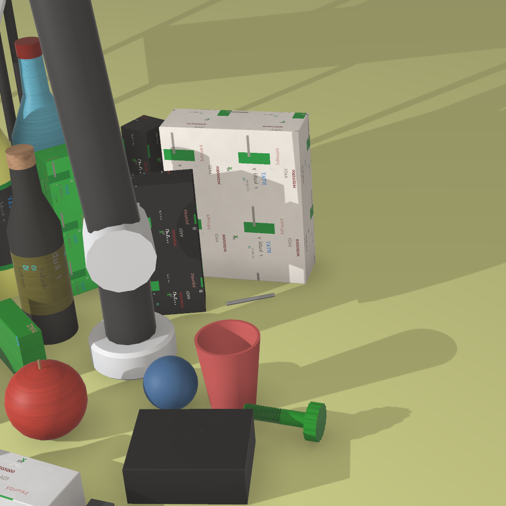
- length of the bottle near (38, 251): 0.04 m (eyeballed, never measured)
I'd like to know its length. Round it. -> Roughly 0.24 m.
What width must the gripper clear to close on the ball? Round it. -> Close to 0.05 m.
